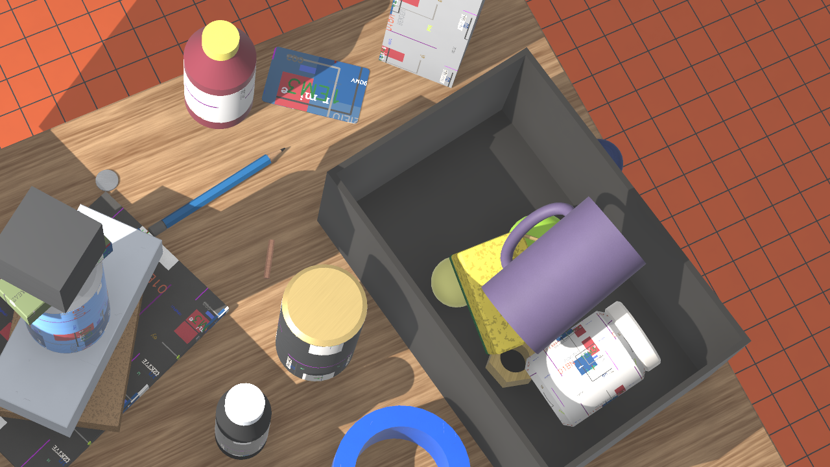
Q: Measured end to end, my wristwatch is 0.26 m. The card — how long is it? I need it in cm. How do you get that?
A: Distance ≈ 151.2 cm
Endpoints: (268, 73), (363, 96)
Apparent span = √((363 - 268)² + (96 - 73)²) = 98 px
Focal length ≈ 1720 px
Real span = distance × apparent span / focal length = 151.2 × 98 / 1720 = 8.6 cm
